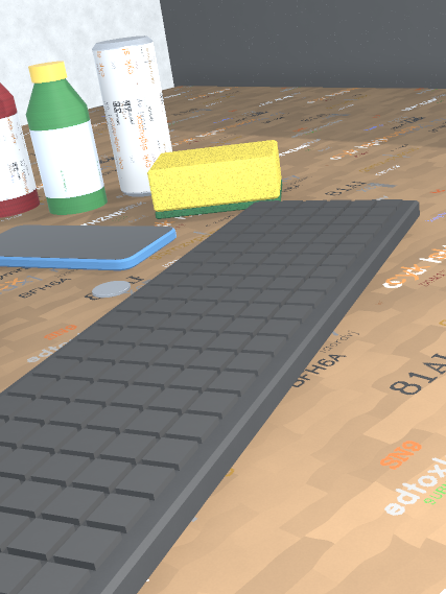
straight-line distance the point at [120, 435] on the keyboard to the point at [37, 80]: 18.3 in
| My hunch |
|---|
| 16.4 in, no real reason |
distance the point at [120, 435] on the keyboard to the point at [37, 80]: 18.3 in
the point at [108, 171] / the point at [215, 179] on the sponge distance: 9.8 in
